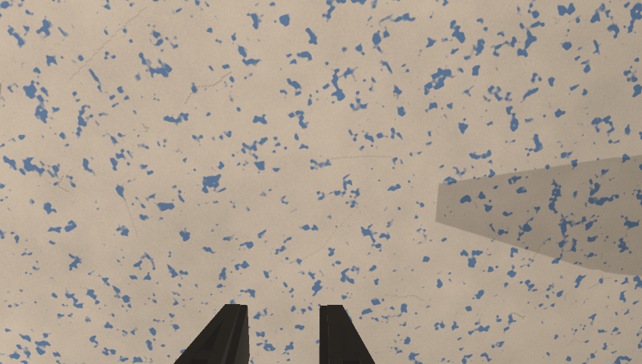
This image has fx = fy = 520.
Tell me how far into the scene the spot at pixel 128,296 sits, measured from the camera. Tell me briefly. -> In camera coordinates, the spot at pixel 128,296 has a depth of 24.1 centimetres.
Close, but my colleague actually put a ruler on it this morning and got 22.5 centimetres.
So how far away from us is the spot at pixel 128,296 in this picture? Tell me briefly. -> In camera coordinates, the spot at pixel 128,296 has a depth of 22.5 centimetres.
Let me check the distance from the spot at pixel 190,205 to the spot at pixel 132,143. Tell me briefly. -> Between the spot at pixel 190,205 and the spot at pixel 132,143, the distance is 3.3 centimetres.
